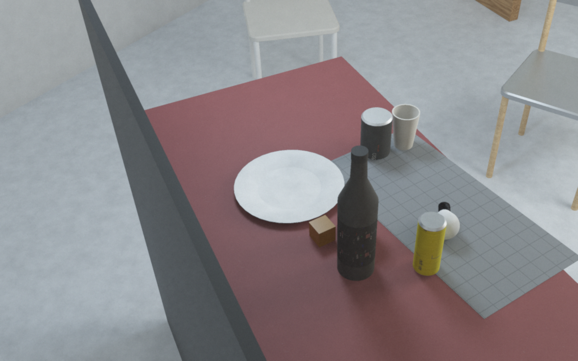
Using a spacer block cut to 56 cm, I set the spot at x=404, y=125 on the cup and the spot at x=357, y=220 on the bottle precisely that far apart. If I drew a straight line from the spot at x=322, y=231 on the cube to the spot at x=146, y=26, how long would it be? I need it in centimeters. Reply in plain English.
Straight line: 389.7 cm.
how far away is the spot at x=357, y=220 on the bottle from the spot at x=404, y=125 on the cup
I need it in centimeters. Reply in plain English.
Based on your figure, 56 cm.
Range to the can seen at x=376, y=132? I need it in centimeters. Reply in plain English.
The depth is 190.5 cm.
